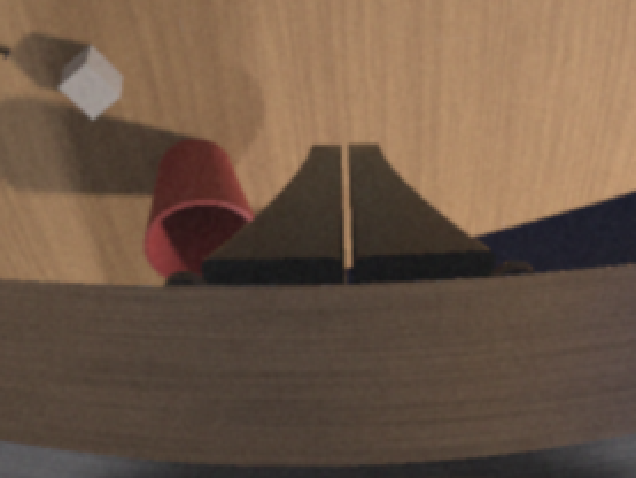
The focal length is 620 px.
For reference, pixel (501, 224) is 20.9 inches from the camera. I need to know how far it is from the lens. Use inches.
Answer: 20.9 inches
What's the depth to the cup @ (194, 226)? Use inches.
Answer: 16.4 inches
